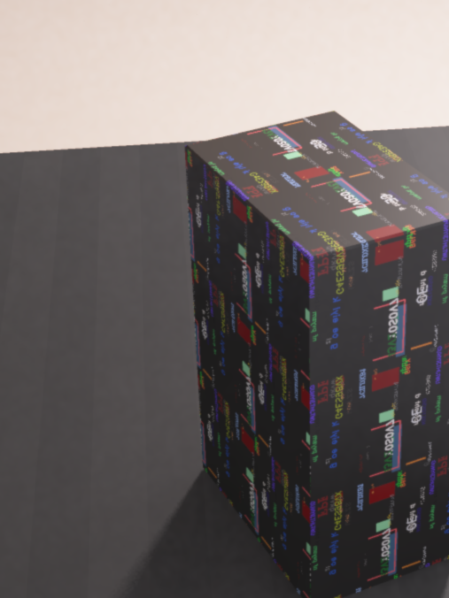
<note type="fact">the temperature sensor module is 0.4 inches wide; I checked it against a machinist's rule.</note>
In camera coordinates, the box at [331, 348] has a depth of 19.5 inches.
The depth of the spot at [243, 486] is 23.3 inches.
